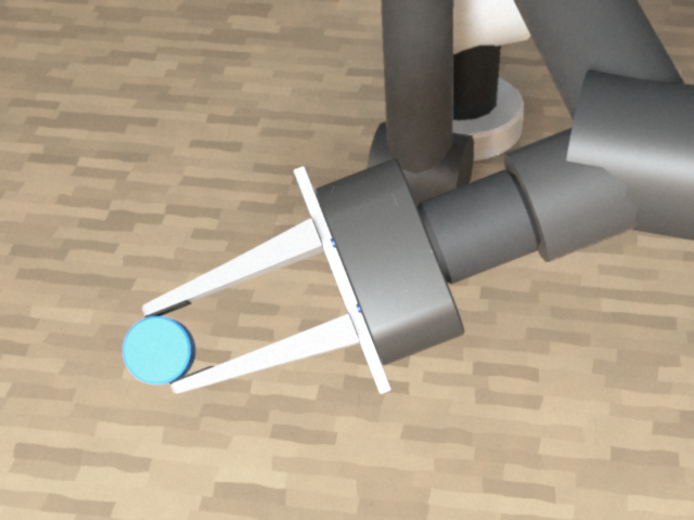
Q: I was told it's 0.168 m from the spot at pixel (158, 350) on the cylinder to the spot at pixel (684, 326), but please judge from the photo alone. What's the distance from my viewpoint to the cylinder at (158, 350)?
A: 0.681 m
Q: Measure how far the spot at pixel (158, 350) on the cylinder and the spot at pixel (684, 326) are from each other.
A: 0.68 m
